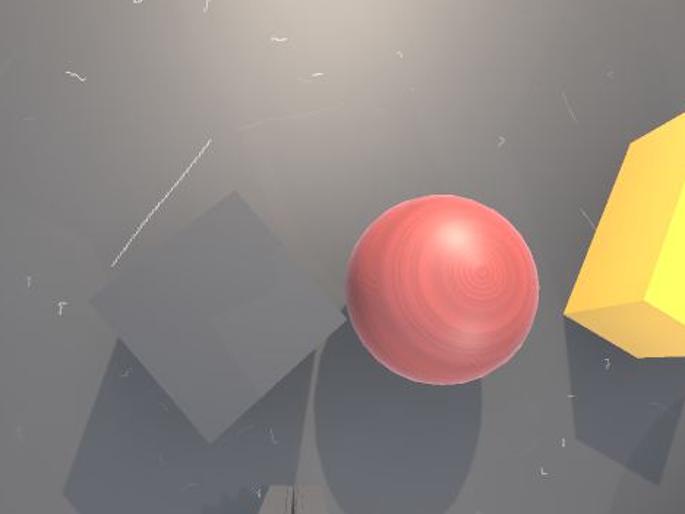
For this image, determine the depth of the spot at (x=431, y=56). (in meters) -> 0.209 m
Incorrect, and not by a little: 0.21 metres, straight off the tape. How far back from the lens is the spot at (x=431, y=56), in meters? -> 0.21 m
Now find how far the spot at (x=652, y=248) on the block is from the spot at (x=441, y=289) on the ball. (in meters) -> 0.086 m
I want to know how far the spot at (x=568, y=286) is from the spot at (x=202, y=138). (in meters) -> 0.148 m
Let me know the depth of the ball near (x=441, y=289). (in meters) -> 0.13 m
